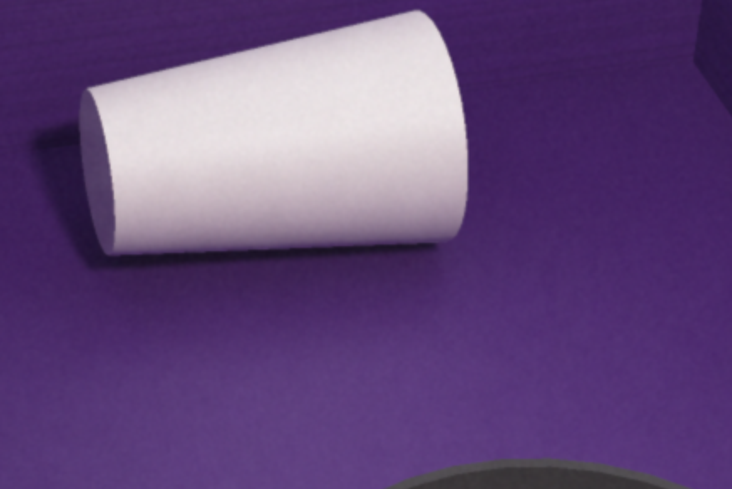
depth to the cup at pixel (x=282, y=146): 0.735 m
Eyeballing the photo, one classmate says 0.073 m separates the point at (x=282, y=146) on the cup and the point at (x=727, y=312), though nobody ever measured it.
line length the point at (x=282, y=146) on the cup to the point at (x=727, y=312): 0.139 m
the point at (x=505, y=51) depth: 0.845 m
